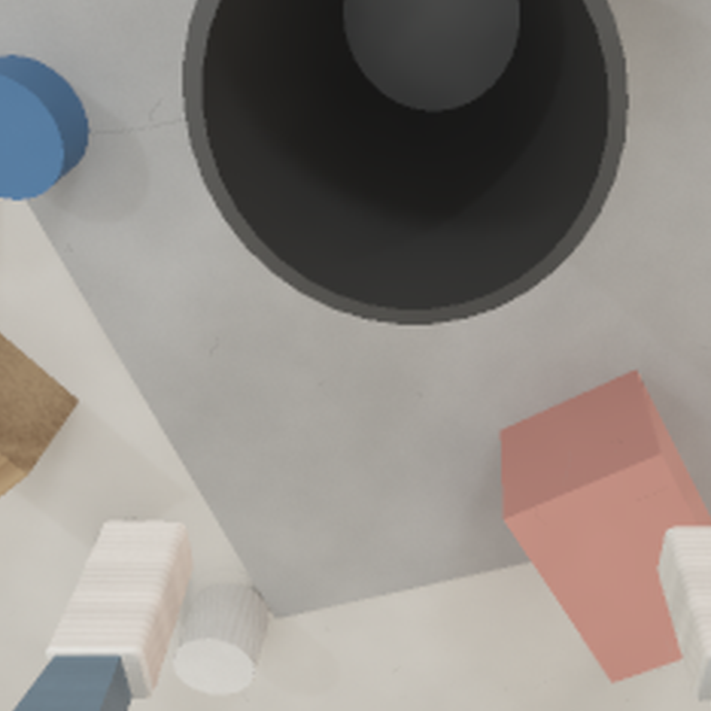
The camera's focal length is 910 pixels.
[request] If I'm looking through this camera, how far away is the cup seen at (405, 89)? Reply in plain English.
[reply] Looks like 0.246 metres.
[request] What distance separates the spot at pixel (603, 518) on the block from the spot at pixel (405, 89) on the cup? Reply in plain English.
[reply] Approximately 0.127 metres.
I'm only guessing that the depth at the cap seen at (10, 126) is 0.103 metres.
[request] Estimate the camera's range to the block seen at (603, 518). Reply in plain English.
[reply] It's about 0.249 metres away.
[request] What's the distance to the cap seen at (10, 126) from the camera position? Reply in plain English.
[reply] Approximately 0.248 metres.
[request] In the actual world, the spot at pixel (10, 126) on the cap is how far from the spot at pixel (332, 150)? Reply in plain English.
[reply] The distance is about 0.091 metres.
